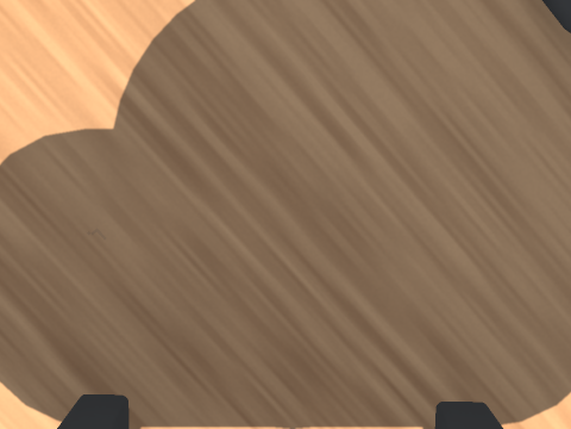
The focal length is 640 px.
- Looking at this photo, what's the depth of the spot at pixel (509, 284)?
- approx. 13.6 centimeters
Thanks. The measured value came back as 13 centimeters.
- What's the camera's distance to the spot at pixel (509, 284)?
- 13 centimeters
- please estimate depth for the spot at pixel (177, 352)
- approx. 12.9 centimeters
